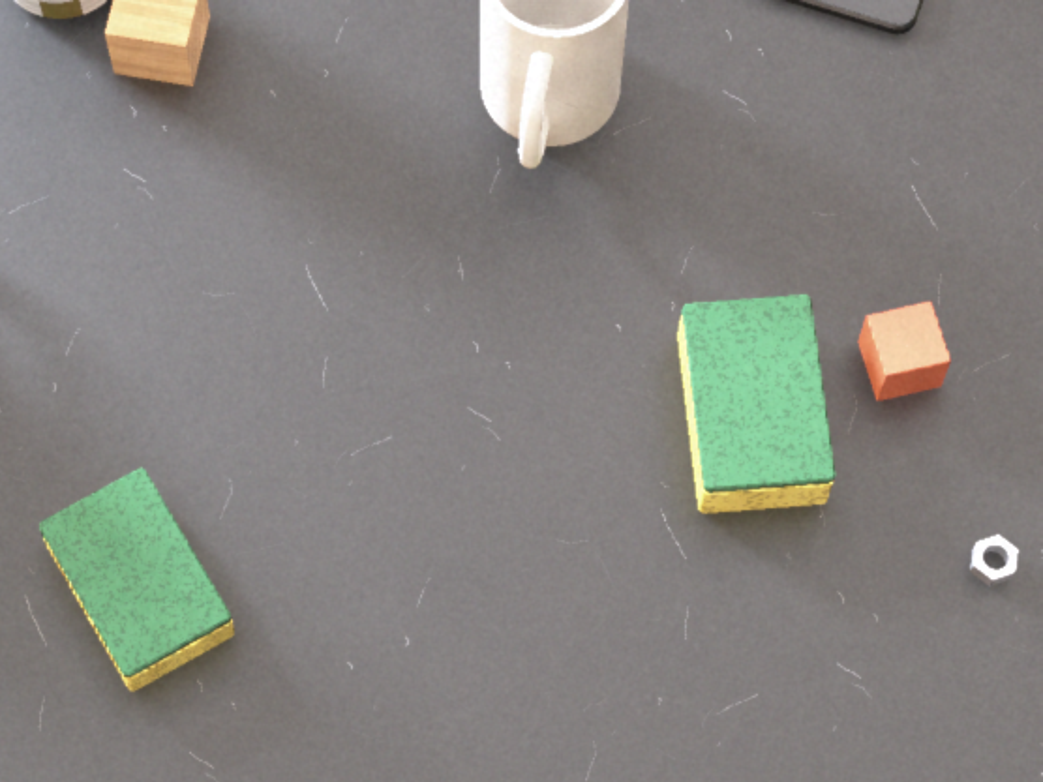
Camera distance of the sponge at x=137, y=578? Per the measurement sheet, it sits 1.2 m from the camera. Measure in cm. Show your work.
Depth = 120.0 cm (from the question)
Answer: 120.0 cm
